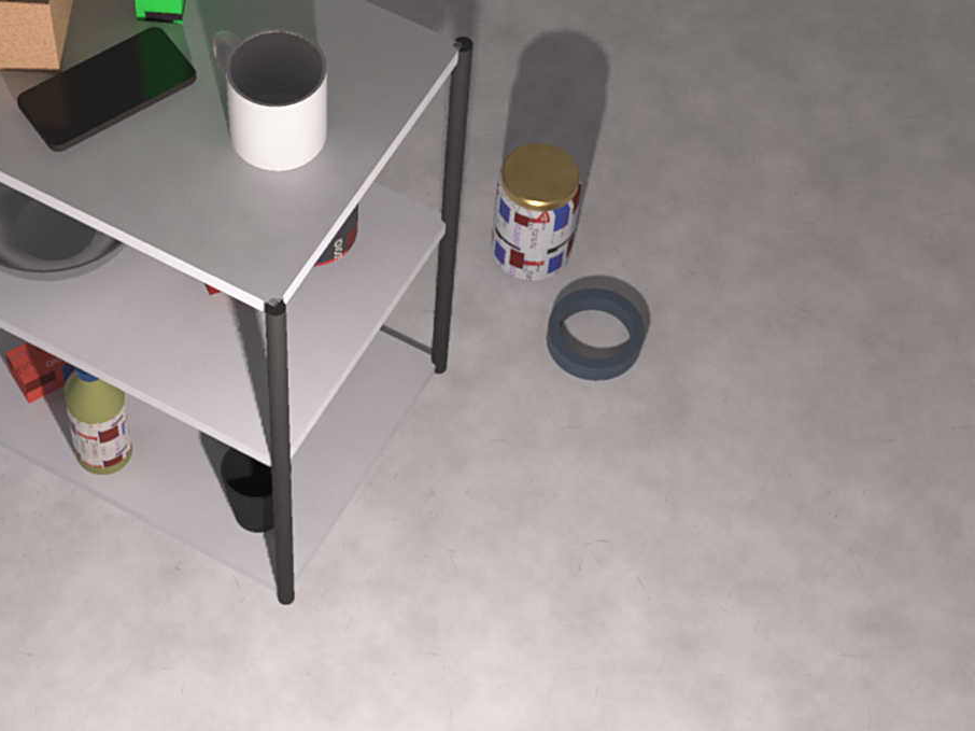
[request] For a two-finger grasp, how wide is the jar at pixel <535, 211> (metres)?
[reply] Width-wise, the jar at pixel <535, 211> comes in at 0.08 m.
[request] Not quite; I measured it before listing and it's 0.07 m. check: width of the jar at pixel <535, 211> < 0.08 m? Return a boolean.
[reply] True
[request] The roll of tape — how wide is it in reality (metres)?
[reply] The width of the roll of tape is 0.08 m.
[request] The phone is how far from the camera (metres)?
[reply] The range from the camera to the phone is 1.66 m.
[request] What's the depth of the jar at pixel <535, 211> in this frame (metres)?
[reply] Along the camera's viewing axis, the jar at pixel <535, 211> is 2.02 m out.
